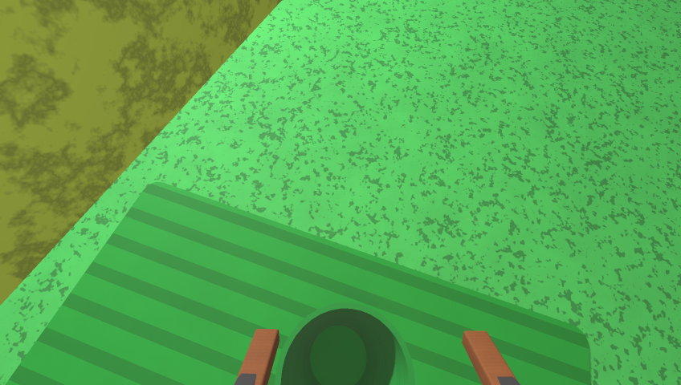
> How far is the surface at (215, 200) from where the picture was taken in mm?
268 mm
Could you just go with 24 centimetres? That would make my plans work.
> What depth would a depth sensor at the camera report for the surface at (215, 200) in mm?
268 mm
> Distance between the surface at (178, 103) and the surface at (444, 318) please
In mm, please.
665 mm
